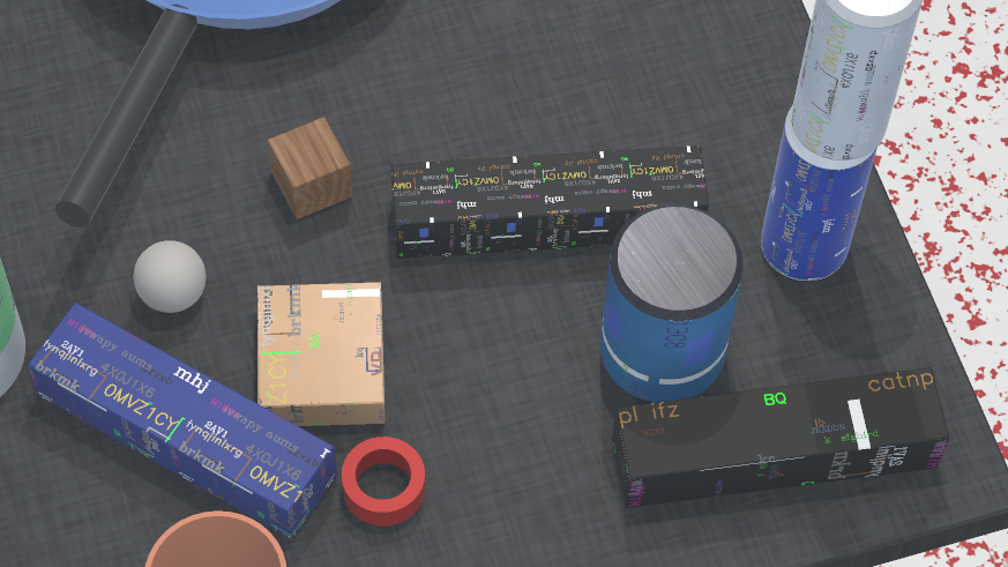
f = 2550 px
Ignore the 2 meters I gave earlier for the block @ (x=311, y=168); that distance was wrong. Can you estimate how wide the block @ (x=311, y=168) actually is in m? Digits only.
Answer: 0.04
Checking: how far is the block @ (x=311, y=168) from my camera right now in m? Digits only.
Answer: 1.52
